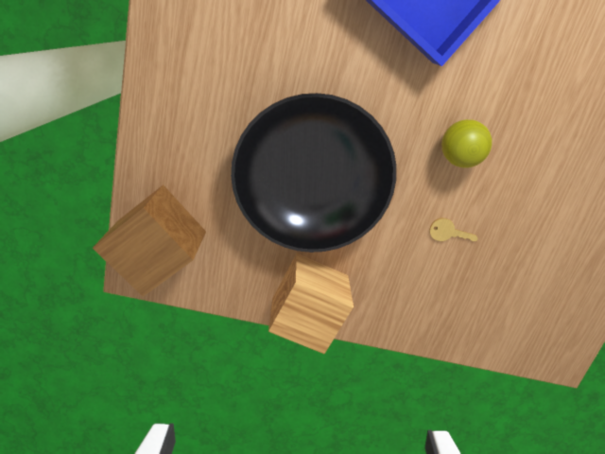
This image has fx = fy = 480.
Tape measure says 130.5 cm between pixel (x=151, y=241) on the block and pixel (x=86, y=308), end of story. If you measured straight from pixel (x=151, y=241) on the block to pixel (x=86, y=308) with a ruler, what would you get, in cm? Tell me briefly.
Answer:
A string stretched from pixel (x=151, y=241) on the block to pixel (x=86, y=308) would measure 130.5 cm.
